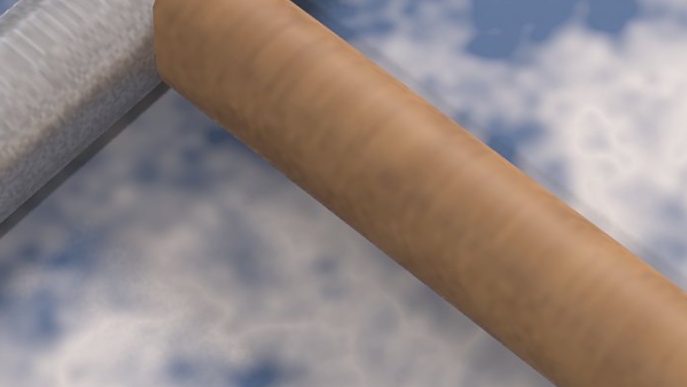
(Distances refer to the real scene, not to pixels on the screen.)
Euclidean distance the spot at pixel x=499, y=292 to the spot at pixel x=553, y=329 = 1.1 centimetres.
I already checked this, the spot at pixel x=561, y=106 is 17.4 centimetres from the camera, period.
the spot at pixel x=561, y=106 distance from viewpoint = 17.4 centimetres.
